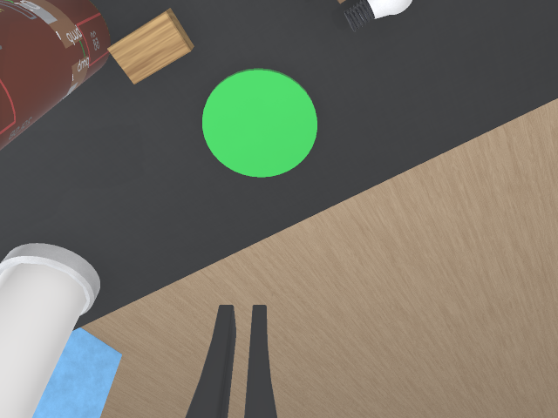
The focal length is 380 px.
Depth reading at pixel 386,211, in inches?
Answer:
57.9 inches
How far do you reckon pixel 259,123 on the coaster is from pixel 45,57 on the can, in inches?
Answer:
5.5 inches
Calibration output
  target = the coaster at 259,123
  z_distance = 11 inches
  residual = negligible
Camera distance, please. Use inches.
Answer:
11 inches
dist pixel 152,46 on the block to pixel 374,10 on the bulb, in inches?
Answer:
5.4 inches
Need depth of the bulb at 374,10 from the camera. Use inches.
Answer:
8.7 inches
